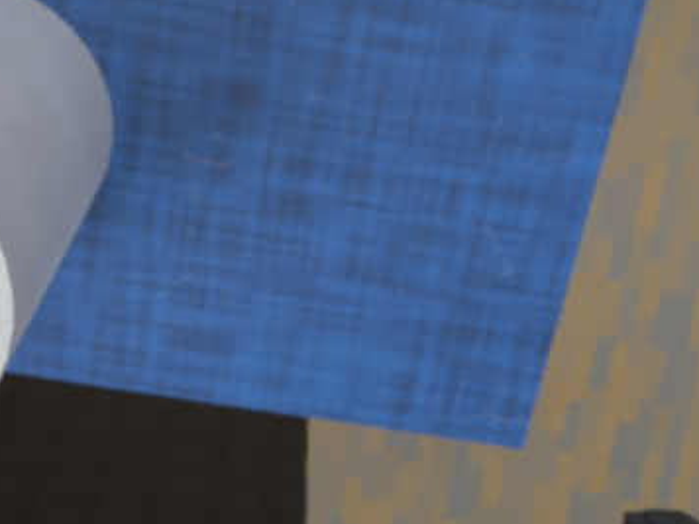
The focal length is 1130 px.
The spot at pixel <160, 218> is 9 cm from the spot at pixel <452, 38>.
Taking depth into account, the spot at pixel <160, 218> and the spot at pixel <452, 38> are 9 cm apart.
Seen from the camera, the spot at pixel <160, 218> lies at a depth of 30 cm.
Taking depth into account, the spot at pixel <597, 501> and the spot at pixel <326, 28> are 114 cm apart.
